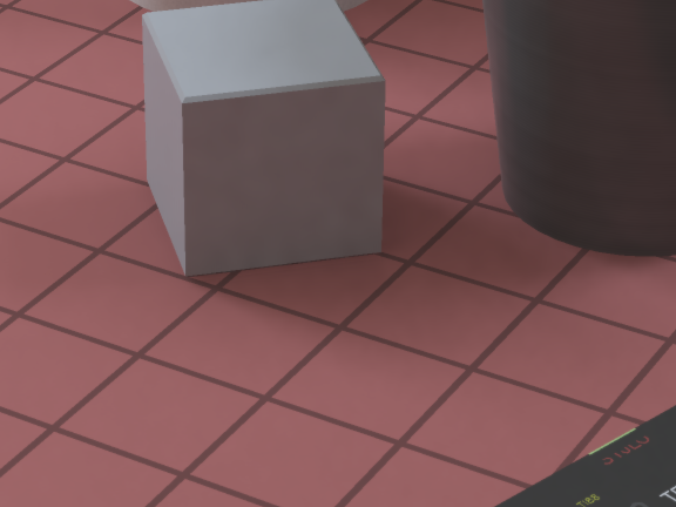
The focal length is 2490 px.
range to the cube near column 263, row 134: 437 mm
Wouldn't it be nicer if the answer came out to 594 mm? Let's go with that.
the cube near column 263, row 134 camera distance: 437 mm
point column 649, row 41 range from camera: 428 mm
